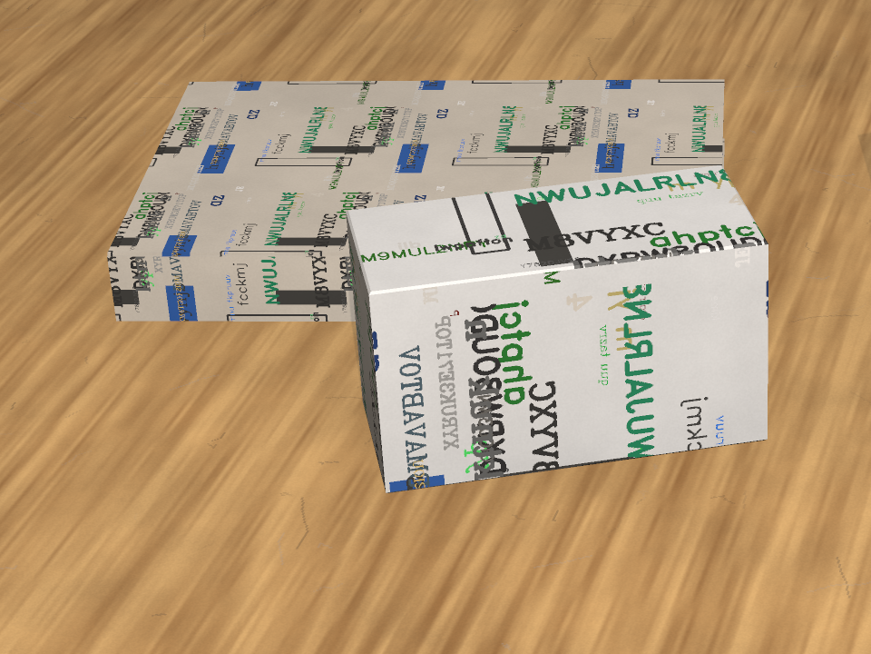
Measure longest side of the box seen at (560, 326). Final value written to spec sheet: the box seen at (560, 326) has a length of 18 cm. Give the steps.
Real size ≈ 18.0 cm, as given
Answer: 18.0 cm
